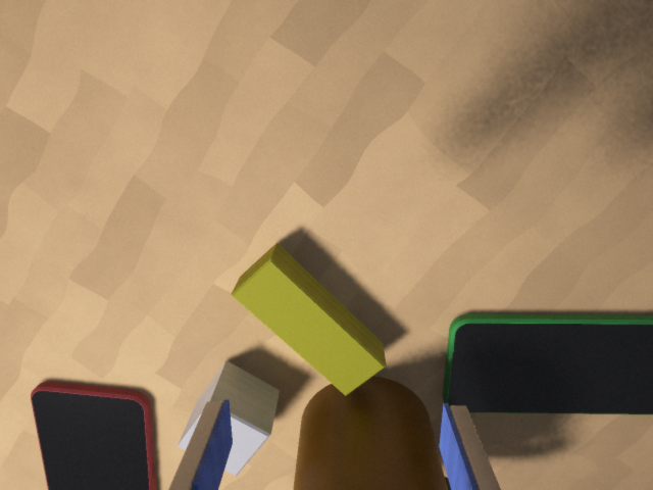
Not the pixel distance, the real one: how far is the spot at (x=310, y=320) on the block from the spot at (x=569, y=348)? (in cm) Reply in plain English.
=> Around 15.3 centimetres, point to point.
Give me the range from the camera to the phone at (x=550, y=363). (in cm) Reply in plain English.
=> It's about 26.1 centimetres away.
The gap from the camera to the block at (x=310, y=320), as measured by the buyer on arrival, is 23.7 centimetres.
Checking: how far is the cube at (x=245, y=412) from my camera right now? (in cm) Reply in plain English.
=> The camera is 25.1 centimetres from the cube at (x=245, y=412).
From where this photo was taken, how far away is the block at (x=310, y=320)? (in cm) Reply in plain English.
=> The depth is 23.7 centimetres.
